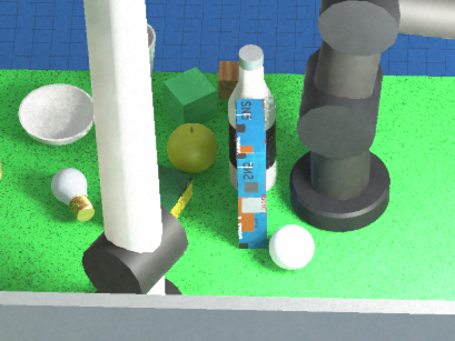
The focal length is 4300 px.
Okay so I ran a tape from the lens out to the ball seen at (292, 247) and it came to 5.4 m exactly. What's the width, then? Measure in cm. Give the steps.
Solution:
Depth = 540.0 cm, as given
Edge pixels: (269, 247), (313, 247)
Size in pixels = 313 − 269 = 44 px
Actual size = depth × size in pixels ÷ focal length = 540.0 × 44 ÷ 4300 = 5.5 cm
